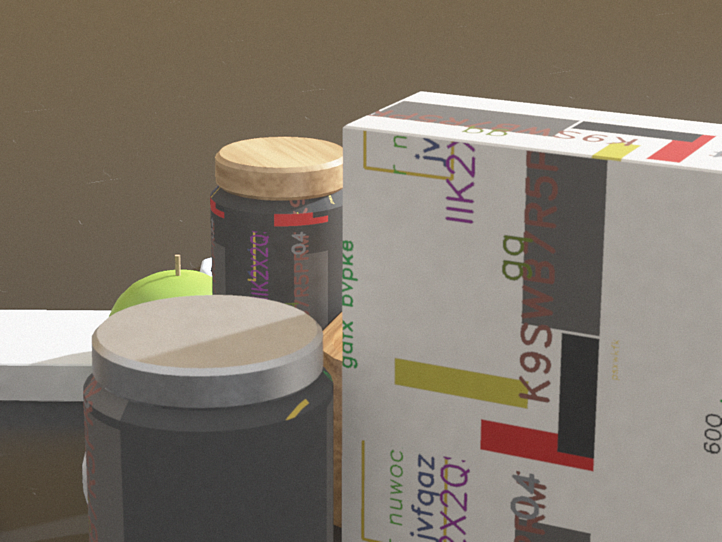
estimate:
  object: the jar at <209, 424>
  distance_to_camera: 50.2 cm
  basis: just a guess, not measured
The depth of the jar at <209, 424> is 62.1 cm.
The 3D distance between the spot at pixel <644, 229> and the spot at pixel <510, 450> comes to 9.3 cm.
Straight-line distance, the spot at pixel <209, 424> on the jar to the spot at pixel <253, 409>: 1.6 cm.
